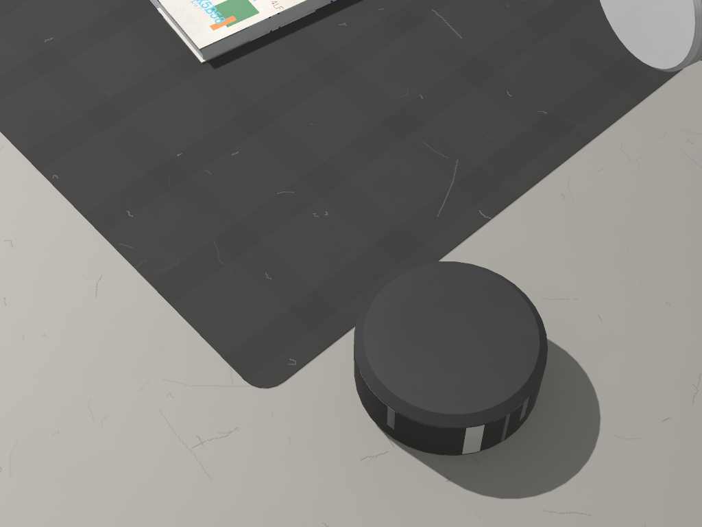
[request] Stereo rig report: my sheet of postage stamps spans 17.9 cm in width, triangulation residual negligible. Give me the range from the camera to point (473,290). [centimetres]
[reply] The camera sees point (473,290) at a depth of 50.1 cm.
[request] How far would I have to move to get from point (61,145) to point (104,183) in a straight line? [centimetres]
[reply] From point (61,145) to point (104,183) it is 3.8 cm.
